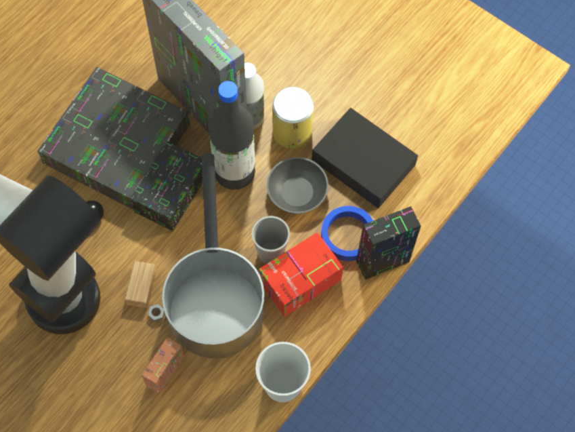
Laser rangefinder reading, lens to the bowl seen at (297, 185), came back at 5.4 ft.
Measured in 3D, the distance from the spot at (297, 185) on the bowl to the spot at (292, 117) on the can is 0.4 ft.
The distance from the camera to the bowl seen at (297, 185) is 5.4 ft.
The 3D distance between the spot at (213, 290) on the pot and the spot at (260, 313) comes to 0.4 ft.
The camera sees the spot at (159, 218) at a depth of 5.2 ft.
